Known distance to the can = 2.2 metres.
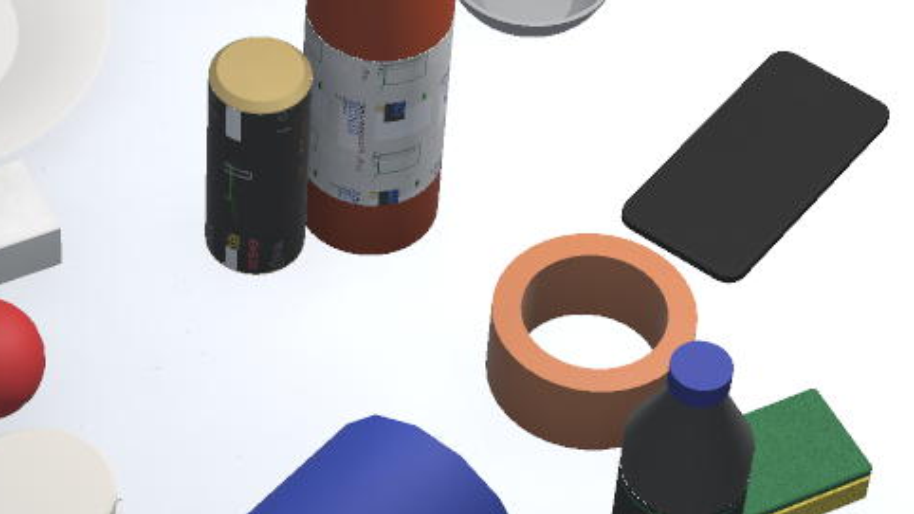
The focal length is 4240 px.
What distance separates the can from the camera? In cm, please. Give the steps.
Distance from the camera ≈ 220.0 cm (your figure)
No estimate is needed, so the answer is 220.0 cm.
